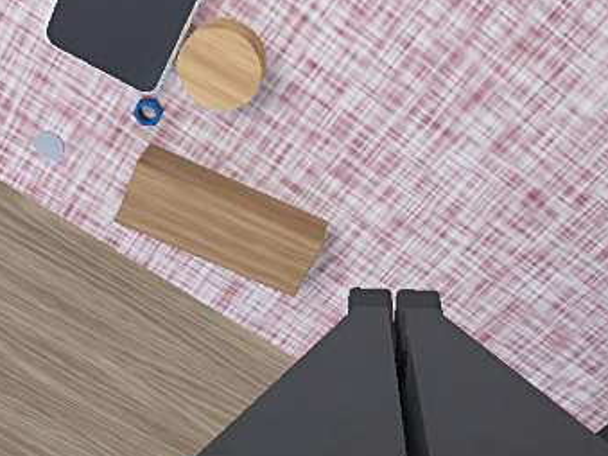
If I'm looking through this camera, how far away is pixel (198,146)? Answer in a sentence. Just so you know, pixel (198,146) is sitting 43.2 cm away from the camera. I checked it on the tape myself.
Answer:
Along the camera's viewing axis, pixel (198,146) is 43.2 cm out.
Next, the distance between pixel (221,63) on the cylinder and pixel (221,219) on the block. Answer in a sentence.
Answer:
A straight line from pixel (221,63) on the cylinder to pixel (221,219) on the block would be 8.9 cm long.
